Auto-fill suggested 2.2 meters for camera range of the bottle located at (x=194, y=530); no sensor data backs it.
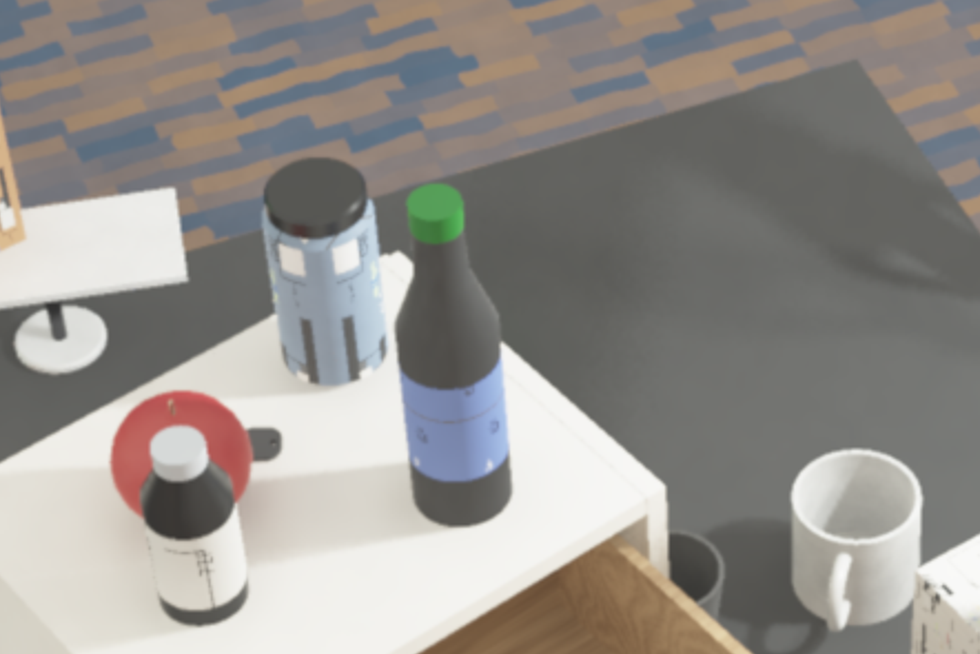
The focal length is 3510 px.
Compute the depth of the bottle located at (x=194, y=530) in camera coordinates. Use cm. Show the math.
True span: about 4.9 cm
Opposite edges: (148, 534), (235, 518)
Span in the image = sqrt((235 - 148)^2 + (534 - 518)^2) = 88 px
Depth = focal length * true span / span in the image = 3510 * 4.9 / 88 = 195.4 cm
